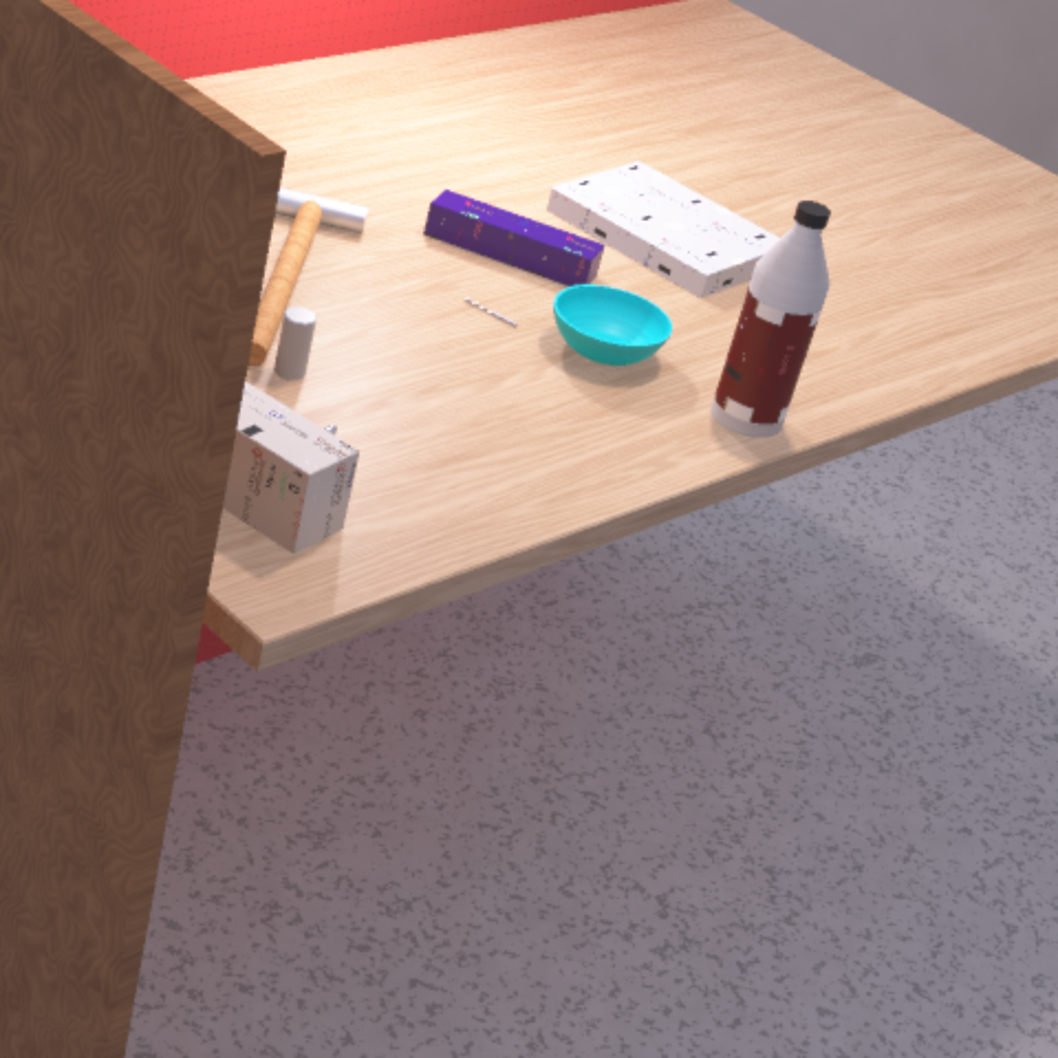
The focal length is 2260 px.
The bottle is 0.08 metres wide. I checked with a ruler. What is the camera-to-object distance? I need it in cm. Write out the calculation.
True size ≈ 8.0 cm (as stated)
Endpoints: (744, 306), (815, 330)
Apparent size = sqrt((815 - 744)^2 + (330 - 306)^2) = 75 px
Depth = focal length * true size / apparent size = 2260 * 8.0 / 75 = 241.1 cm
